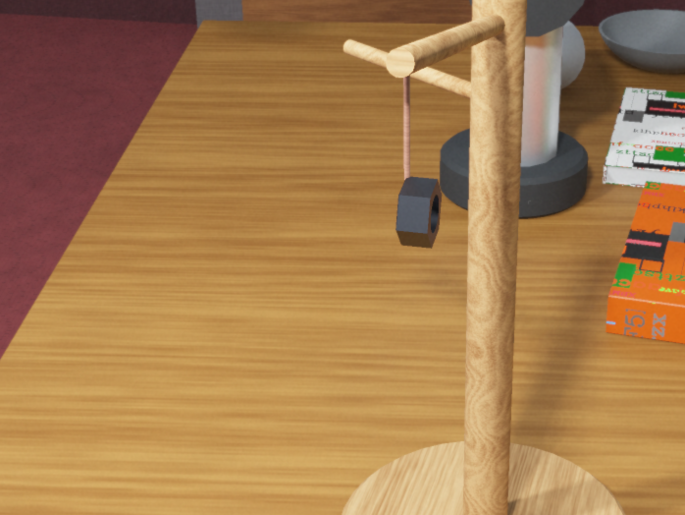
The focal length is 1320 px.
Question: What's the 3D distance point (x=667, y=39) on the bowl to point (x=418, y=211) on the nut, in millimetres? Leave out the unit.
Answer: 1021

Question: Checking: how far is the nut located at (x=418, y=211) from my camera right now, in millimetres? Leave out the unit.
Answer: 410

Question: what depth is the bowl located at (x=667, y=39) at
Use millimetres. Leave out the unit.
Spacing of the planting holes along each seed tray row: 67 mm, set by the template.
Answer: 1357

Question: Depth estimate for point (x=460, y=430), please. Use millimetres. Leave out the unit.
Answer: 777

